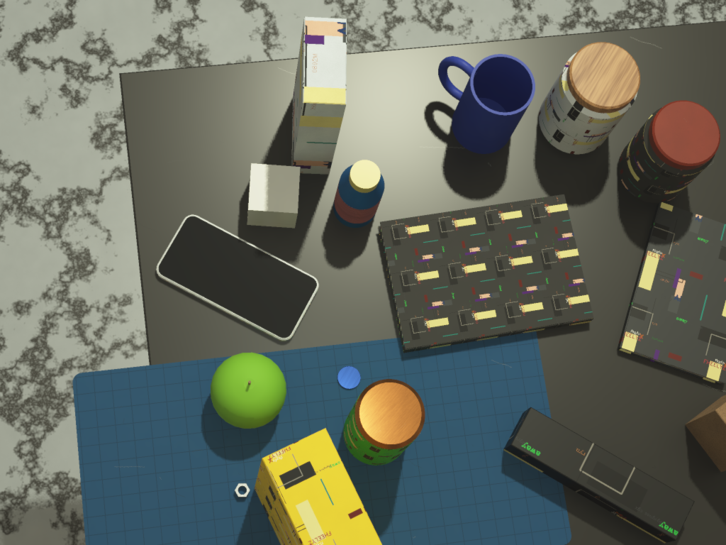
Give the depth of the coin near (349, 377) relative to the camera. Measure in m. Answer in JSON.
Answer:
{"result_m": 1.36}
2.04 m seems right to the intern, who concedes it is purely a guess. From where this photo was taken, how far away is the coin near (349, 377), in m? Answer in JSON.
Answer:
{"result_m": 1.36}
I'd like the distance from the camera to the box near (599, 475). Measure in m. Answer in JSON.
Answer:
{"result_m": 1.33}
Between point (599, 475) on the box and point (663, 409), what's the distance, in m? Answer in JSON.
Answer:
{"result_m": 0.12}
